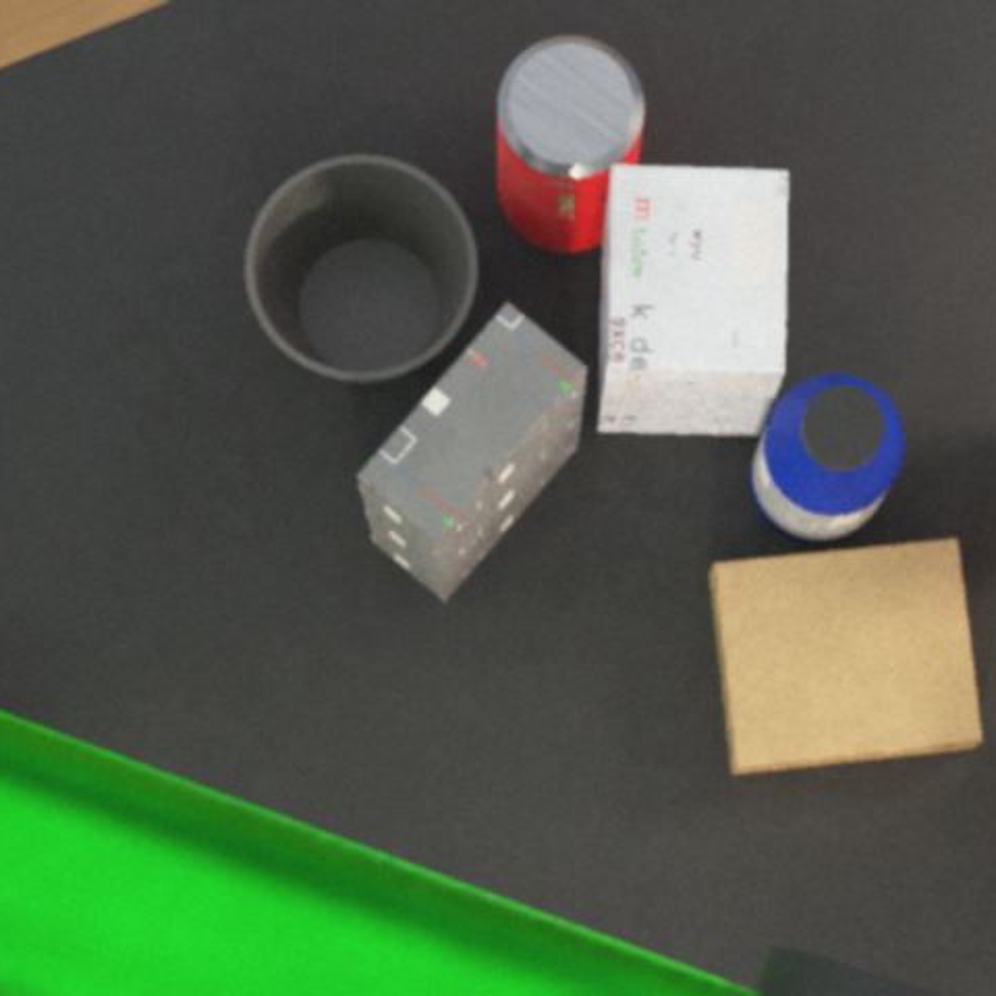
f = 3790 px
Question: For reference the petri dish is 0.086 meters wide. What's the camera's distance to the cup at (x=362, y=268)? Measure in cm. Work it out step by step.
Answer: Real size ≈ 8.5 cm
Opposite edges: (281, 348), (441, 188)
Apparent size = √((441 - 281)² + (348 - 188)²) = 226 px
Depth = focal length × real size / apparent size = 3790 × 8.5 / 226 = 142.5 cm
